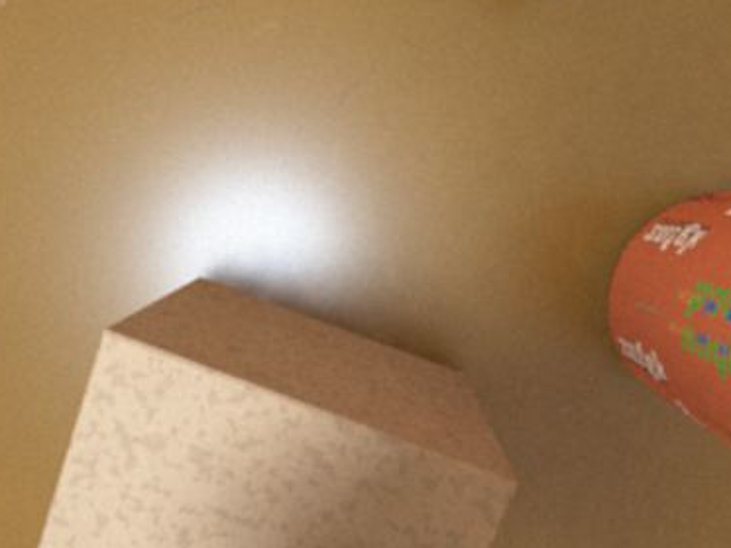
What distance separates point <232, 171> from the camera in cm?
Approx. 18.4 centimetres.
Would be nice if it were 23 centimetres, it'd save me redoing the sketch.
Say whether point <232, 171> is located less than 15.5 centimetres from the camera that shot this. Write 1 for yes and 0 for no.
0
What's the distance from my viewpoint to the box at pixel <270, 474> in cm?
Approx. 12.3 centimetres.
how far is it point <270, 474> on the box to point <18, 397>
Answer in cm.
Approx. 12.4 centimetres.
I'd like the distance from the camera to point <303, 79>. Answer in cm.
Approx. 18 centimetres.
